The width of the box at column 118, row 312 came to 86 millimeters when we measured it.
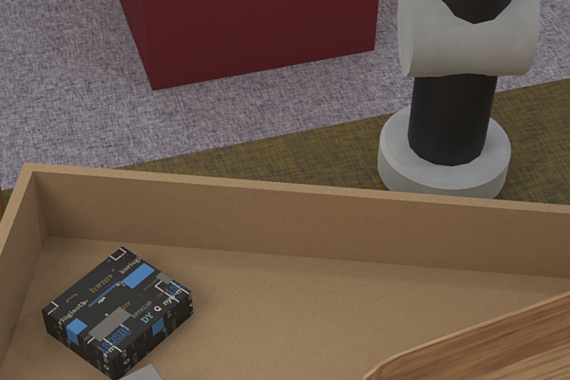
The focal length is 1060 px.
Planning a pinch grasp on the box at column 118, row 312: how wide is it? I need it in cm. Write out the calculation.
Actual span ≈ 8.6 cm (your figure)
No estimate is needed, so the answer is 8.6 cm.
